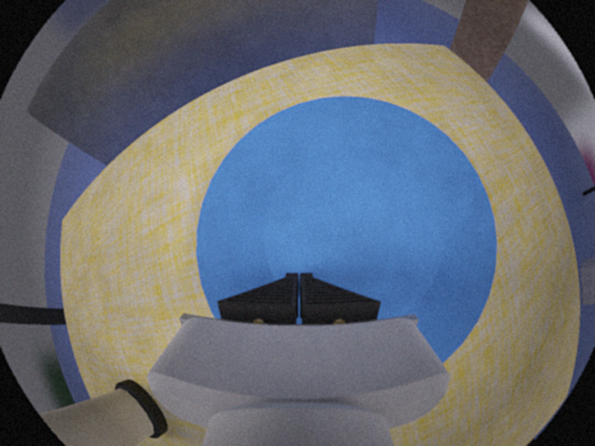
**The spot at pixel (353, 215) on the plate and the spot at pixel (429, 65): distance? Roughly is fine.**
Approximately 29 cm.

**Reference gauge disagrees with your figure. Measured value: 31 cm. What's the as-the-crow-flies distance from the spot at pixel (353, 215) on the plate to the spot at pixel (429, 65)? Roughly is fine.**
31 cm.

